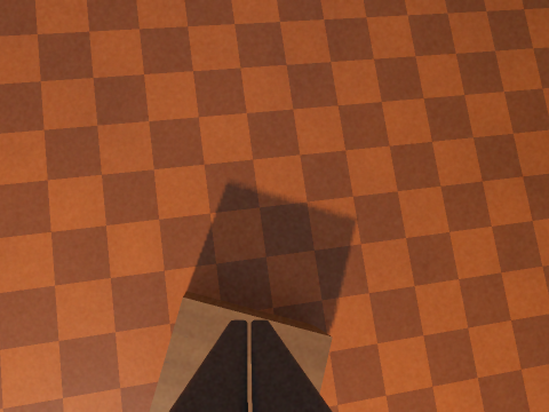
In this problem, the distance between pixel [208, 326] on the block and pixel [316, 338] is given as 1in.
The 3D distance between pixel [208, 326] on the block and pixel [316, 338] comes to 1in.
